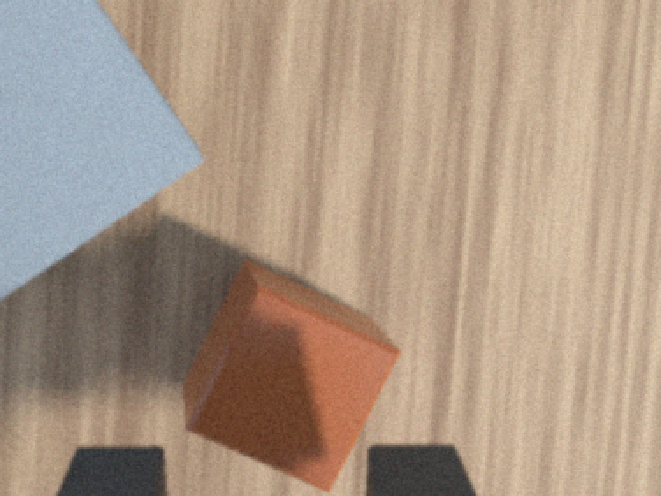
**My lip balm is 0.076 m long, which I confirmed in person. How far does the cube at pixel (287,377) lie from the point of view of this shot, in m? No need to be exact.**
0.13

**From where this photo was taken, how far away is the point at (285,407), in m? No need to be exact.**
0.13

